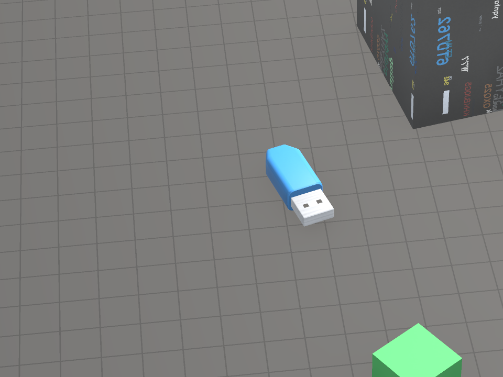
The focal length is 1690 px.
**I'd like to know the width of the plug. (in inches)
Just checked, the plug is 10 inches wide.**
That 10 inches doesn't fit this picture. I'd estimate 0.6 inches.

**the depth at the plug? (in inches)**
Approximately 24.3 inches.

